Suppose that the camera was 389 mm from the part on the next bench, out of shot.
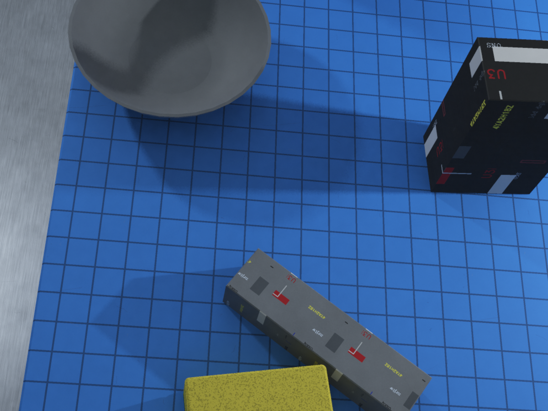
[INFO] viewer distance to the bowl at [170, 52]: 827 mm
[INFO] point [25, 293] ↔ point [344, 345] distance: 991 mm
